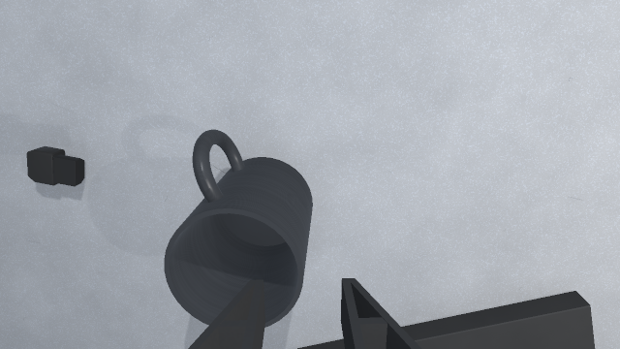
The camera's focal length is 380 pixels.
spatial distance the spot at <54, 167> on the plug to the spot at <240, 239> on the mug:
0.159 m
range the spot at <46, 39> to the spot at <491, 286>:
0.413 m
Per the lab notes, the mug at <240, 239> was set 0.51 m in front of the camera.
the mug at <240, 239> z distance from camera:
0.51 m
